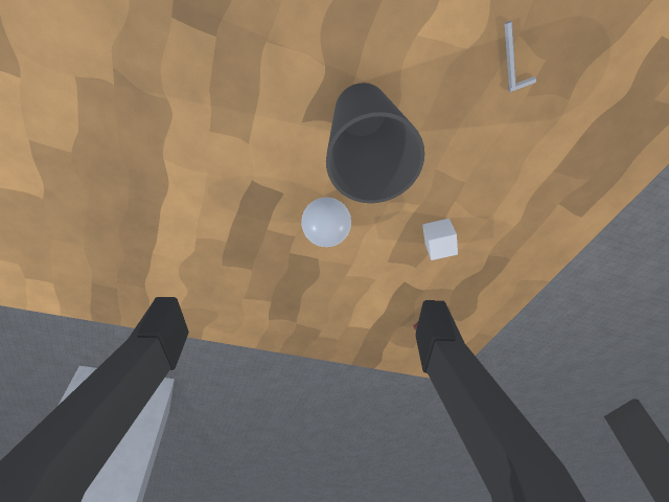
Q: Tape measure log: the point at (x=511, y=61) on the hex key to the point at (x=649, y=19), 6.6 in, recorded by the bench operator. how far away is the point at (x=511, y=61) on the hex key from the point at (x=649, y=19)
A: 6.6 in
